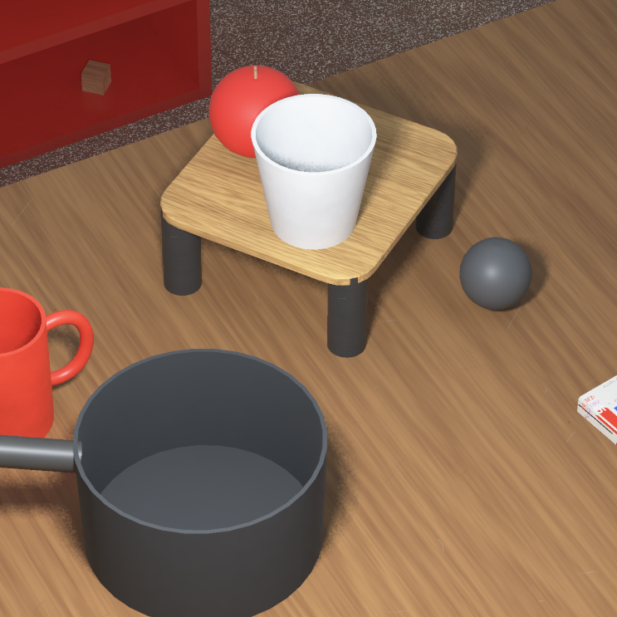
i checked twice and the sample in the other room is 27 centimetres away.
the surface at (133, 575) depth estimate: 186 centimetres
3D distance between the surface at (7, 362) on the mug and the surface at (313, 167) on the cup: 28 centimetres
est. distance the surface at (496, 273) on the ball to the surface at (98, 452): 33 centimetres
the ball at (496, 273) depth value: 206 centimetres
